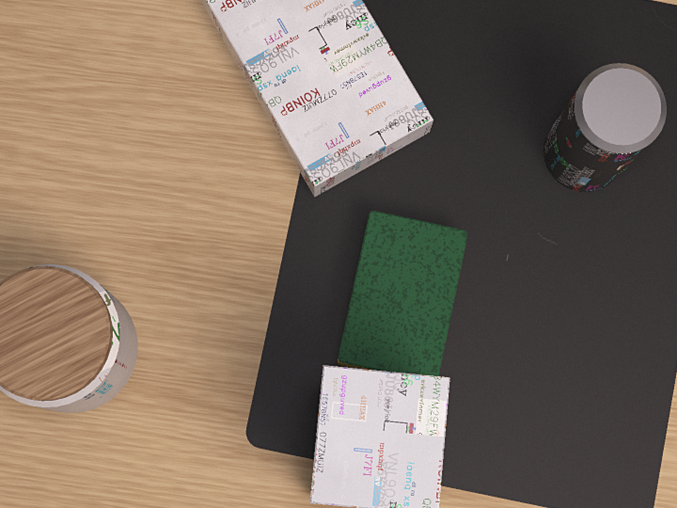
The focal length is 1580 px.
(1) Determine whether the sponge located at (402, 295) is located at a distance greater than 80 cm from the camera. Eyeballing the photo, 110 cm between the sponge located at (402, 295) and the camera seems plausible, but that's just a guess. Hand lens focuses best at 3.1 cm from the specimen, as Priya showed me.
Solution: yes
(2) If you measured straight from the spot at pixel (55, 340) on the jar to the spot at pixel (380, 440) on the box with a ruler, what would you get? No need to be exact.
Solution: 20 cm
